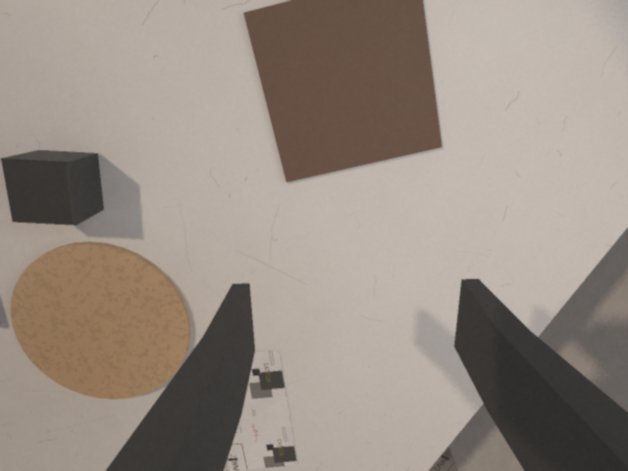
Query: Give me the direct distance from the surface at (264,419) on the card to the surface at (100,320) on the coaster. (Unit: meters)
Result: 0.112 m
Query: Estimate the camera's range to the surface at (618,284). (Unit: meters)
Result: 0.562 m
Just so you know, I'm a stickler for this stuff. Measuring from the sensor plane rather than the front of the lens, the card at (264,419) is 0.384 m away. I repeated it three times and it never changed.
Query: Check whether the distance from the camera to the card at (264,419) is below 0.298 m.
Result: no
